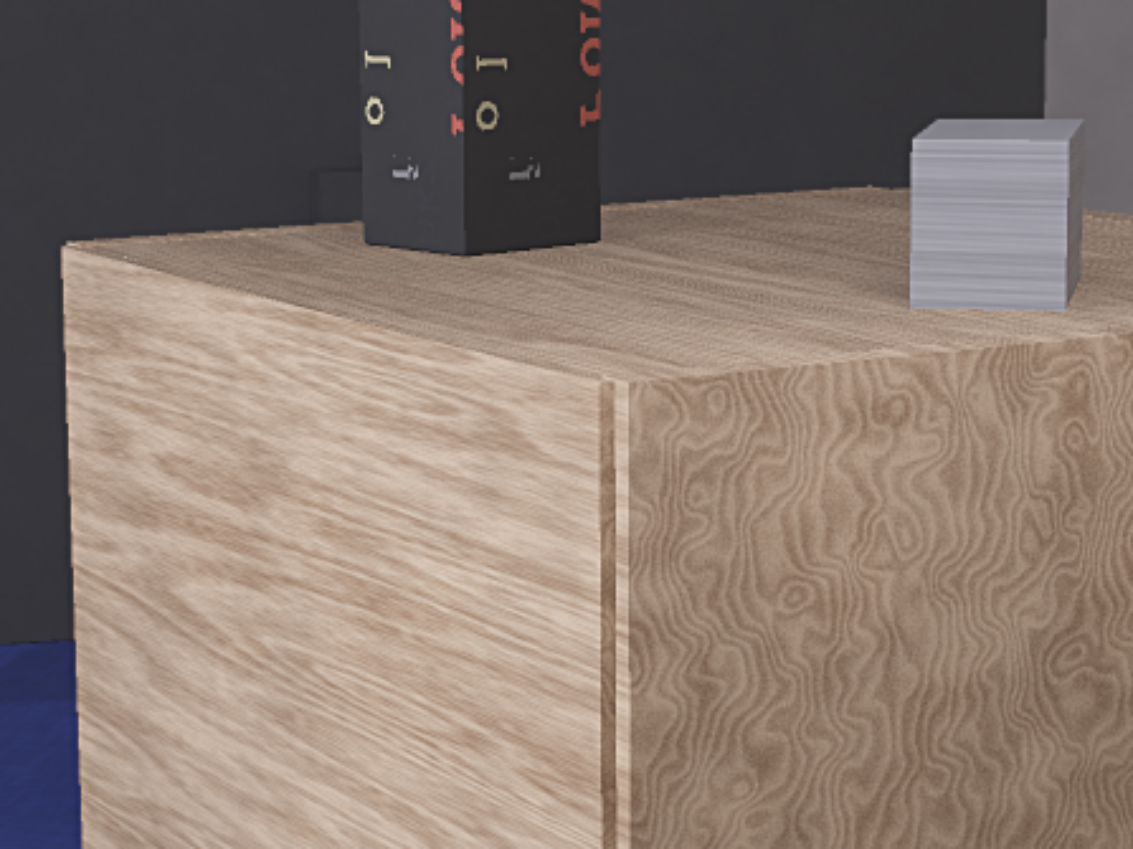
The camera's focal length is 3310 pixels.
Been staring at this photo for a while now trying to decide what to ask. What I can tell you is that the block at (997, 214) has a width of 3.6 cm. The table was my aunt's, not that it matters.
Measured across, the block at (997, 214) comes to 3.6 cm.
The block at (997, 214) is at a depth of 67.3 cm.
